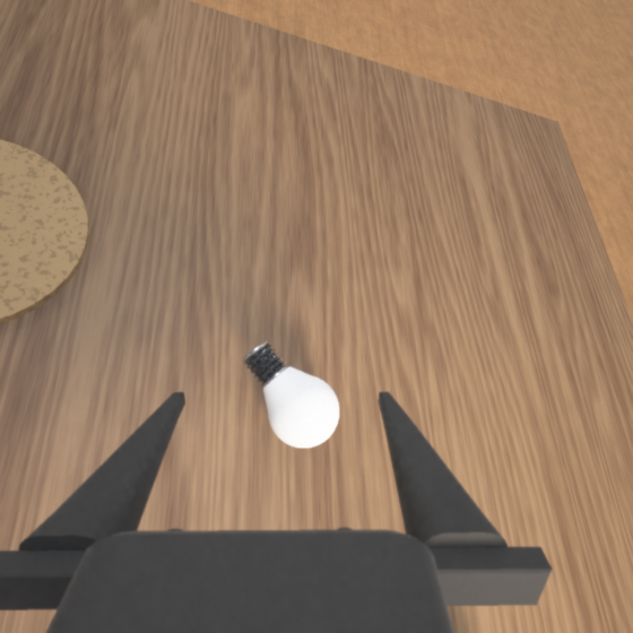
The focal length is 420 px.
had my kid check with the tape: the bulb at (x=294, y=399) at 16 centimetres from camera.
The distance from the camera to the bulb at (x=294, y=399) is 16 centimetres.
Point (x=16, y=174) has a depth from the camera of 18.3 centimetres.
